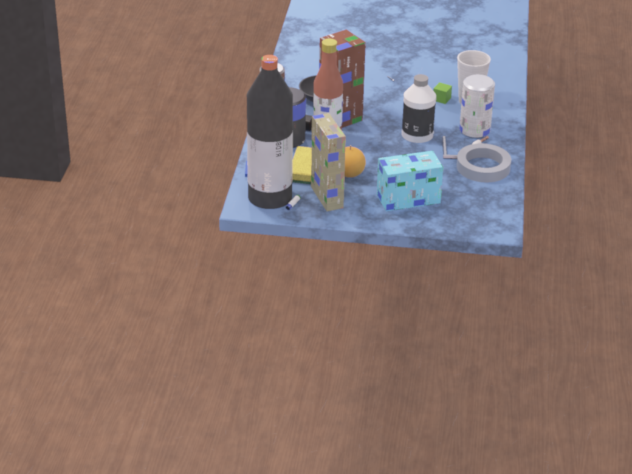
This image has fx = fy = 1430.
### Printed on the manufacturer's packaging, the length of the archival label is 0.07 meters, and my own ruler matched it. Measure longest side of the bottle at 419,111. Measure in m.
Approximately 0.15 meters.

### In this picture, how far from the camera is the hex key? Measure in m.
About 2.98 meters.

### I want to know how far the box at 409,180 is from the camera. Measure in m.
I'd estimate 2.79 meters.

